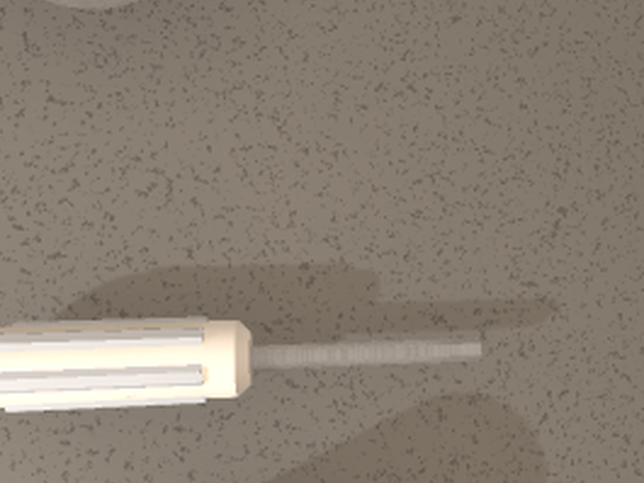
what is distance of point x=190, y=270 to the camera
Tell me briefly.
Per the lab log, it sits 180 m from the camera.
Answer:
180 m can't be right. It looks like about 180 mm.
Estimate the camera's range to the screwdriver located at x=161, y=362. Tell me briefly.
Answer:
Close to 158 mm.
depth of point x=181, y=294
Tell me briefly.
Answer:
Point x=181, y=294 sits about 179 mm away.
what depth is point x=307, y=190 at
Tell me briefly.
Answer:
The camera is 184 mm from point x=307, y=190.
